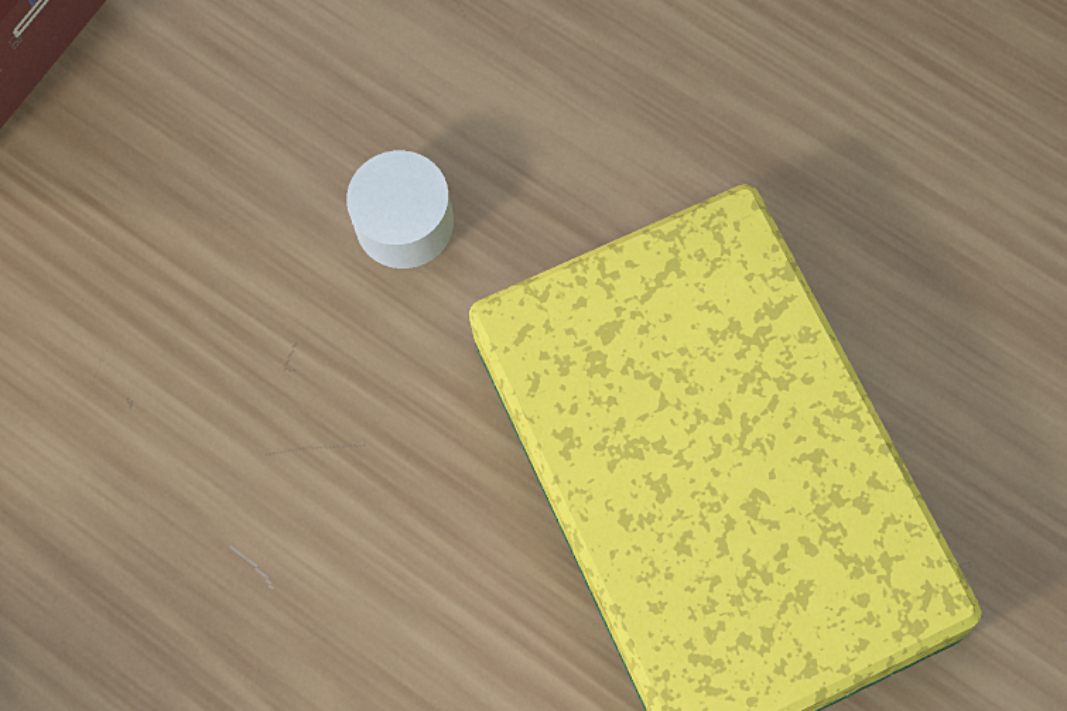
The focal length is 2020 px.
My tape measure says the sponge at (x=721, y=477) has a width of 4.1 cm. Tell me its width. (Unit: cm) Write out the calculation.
True size ≈ 4.1 cm (as stated)
No estimate is needed, so the answer is 4.1 cm.
